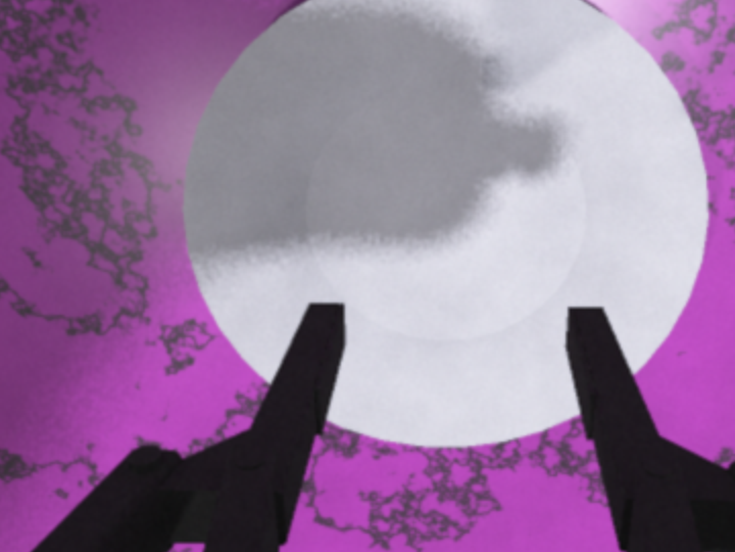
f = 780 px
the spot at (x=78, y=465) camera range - 31 cm
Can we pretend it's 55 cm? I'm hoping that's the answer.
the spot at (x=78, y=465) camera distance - 31 cm
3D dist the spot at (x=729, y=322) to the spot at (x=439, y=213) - 11 cm
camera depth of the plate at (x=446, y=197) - 24 cm
